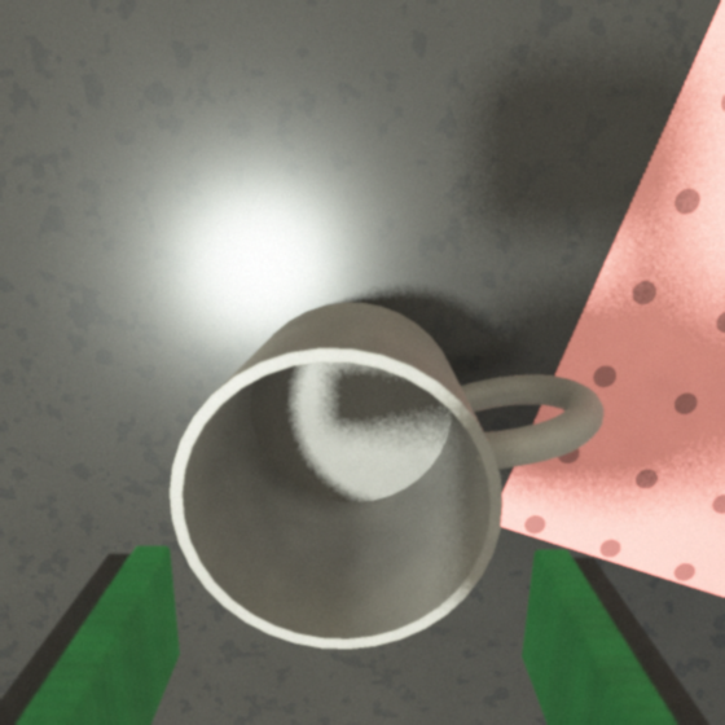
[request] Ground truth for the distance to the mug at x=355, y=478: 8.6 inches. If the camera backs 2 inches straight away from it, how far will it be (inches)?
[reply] 10.6 inches
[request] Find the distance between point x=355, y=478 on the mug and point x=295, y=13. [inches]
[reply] 6.8 inches
